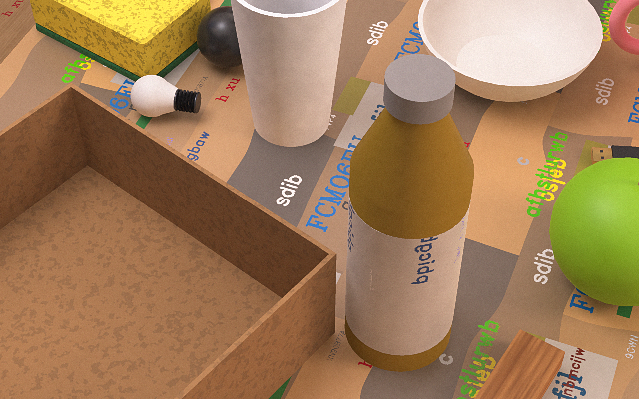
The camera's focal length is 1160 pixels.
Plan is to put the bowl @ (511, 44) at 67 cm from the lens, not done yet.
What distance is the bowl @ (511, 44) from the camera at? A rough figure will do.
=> About 77 cm from the camera.
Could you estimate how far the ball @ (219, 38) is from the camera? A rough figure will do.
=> 73 cm, roughly.
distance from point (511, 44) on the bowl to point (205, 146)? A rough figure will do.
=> Straight line: 22 cm.
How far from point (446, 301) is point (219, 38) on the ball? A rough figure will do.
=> approx 25 cm
